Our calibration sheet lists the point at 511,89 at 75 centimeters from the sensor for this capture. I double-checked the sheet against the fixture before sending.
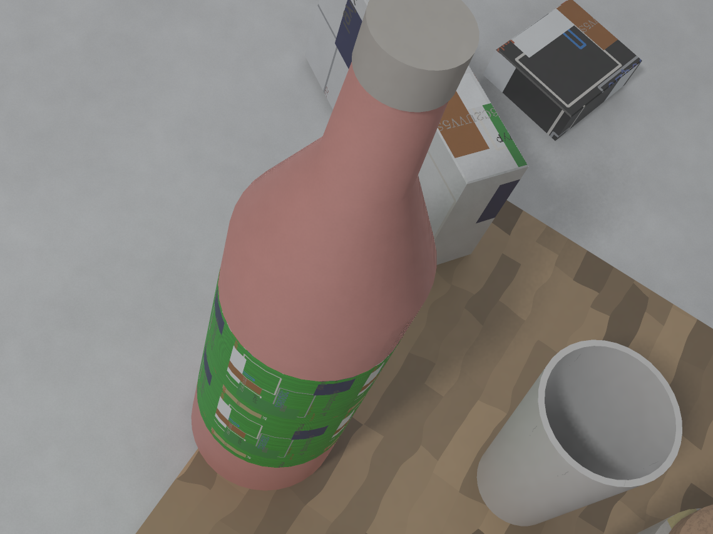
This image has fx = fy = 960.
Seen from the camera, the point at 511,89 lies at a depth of 75 centimeters.
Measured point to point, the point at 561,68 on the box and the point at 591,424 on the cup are 31 centimeters apart.
